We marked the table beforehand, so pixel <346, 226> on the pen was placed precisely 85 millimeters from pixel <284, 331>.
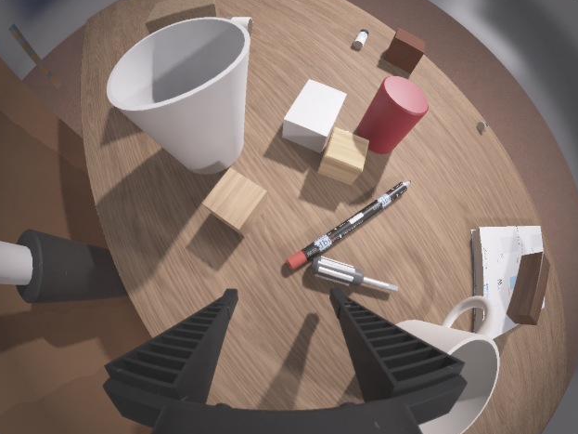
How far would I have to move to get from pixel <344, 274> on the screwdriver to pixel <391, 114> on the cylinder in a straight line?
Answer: In the real scene, pixel <344, 274> on the screwdriver and pixel <391, 114> on the cylinder are separated by 113 millimeters, point to point.
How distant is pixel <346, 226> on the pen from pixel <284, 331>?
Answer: Between pixel <346, 226> on the pen and pixel <284, 331>, the distance is 85 millimeters.
